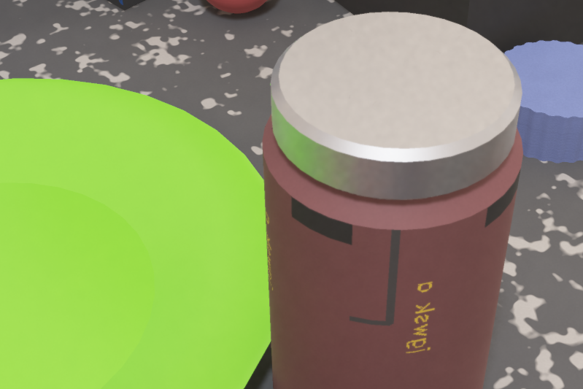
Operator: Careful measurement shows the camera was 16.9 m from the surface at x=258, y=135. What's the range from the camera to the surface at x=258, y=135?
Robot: I think there's been a mix-up: it looks like 16.9 inches, not 16.9 m.
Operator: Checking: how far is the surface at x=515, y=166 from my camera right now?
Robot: 9.8 inches
